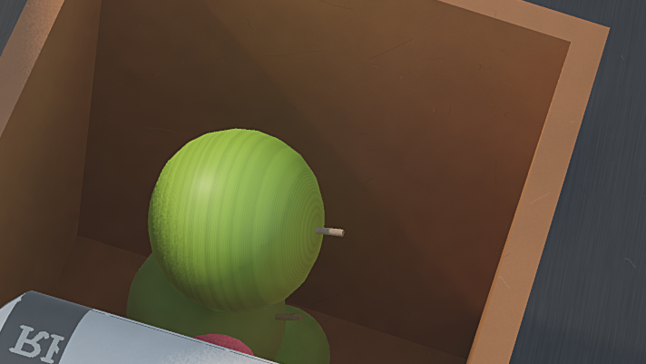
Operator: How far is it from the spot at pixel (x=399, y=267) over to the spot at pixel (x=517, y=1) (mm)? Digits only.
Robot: 168
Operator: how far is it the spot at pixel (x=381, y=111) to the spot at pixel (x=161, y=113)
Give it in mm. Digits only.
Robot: 96
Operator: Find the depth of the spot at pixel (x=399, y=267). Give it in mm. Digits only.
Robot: 1135
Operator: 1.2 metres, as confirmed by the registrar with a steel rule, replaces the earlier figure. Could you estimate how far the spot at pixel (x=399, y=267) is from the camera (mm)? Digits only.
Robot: 1200
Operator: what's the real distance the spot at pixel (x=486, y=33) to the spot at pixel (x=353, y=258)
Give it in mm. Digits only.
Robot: 173
